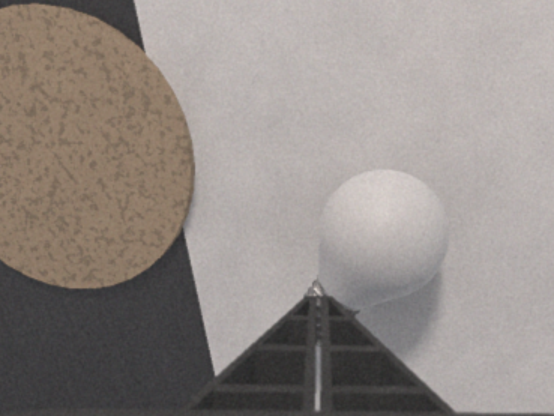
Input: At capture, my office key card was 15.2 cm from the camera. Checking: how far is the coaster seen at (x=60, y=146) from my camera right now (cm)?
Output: 17.6 cm.
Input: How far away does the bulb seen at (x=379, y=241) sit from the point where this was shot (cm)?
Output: 12.5 cm.
